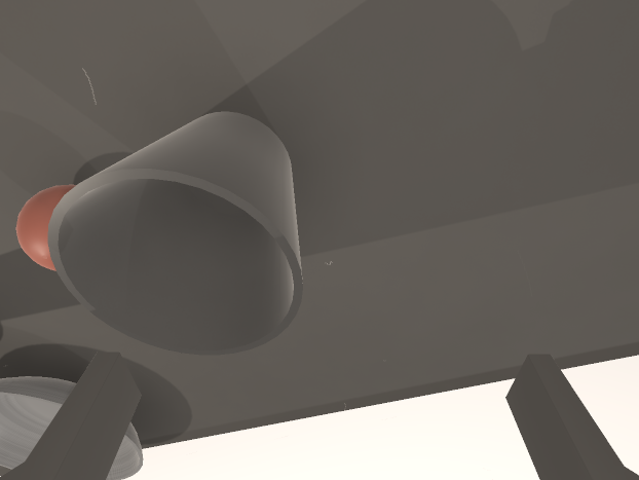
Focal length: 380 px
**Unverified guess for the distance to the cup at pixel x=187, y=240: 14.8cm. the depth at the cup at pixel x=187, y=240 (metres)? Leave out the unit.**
0.175

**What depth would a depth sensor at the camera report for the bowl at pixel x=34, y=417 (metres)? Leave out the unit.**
0.344

